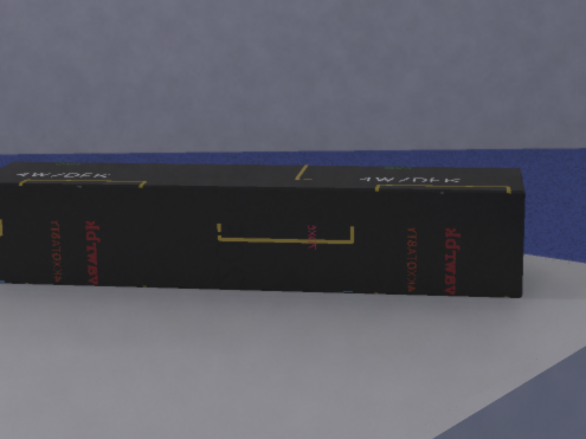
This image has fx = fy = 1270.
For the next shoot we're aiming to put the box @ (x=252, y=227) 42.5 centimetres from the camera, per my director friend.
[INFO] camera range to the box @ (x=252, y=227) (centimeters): 46.5
